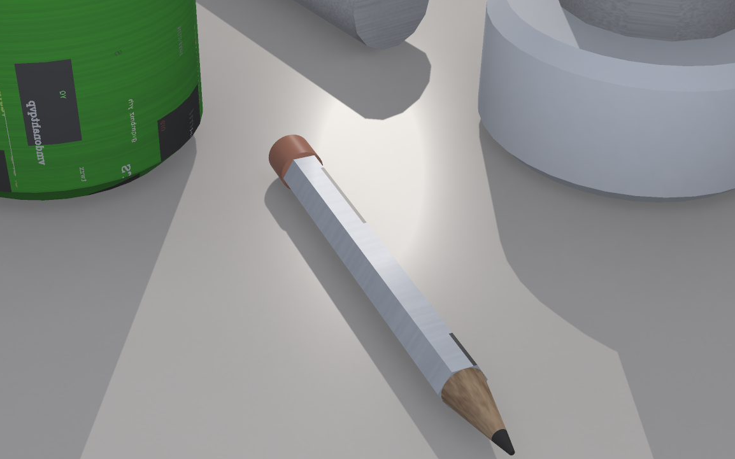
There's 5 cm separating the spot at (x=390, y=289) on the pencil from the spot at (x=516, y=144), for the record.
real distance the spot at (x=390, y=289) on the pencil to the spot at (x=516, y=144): 5 cm
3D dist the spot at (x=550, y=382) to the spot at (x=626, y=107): 5 cm
